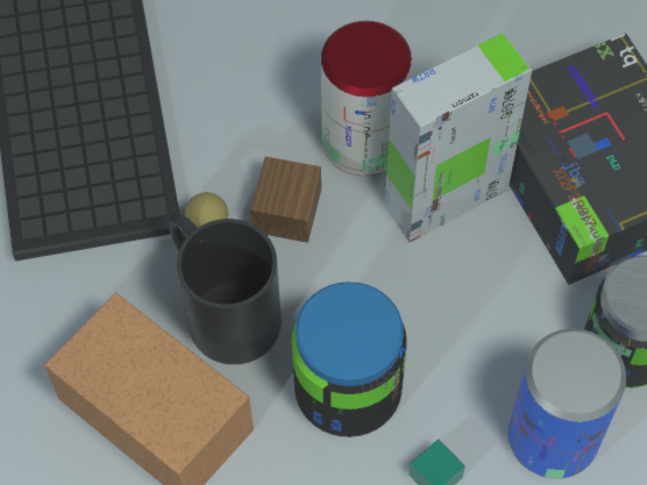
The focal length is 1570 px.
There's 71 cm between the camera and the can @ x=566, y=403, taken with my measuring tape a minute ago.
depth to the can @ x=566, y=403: 71 cm
